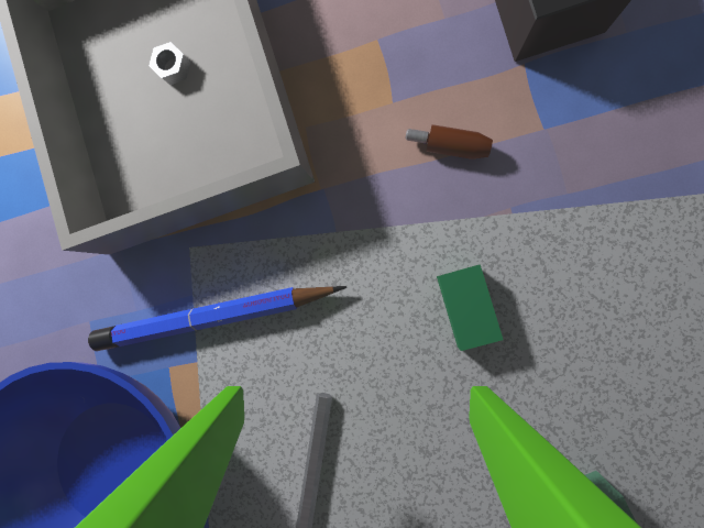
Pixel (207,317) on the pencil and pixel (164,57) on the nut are 13.5 cm apart.
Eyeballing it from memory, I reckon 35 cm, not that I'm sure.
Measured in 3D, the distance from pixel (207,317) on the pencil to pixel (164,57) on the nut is 13.5 cm.
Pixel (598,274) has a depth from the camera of 20.2 cm.
